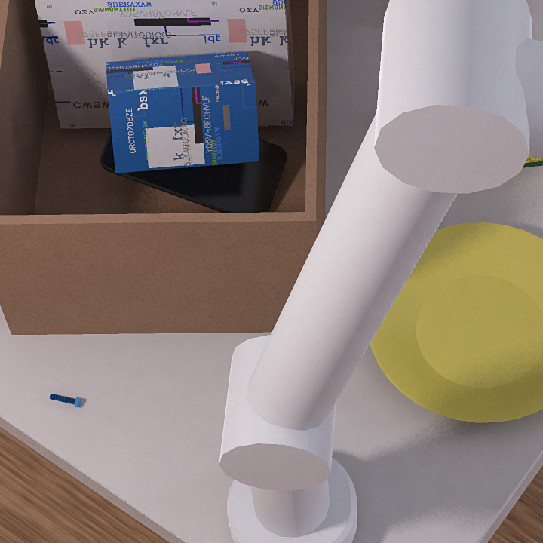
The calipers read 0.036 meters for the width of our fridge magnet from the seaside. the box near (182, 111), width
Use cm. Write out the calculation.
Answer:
Depth: about 142.6 cm
Endpoints: (110, 117), (255, 105)
Size in the image = sqrt((255 - 110)^2 + (117 - 105)^2) = 145 px
Focal length: about 1770 px
True size = depth * size in the image / focal length = 142.6 * 145 / 1770 = 11.7 cm
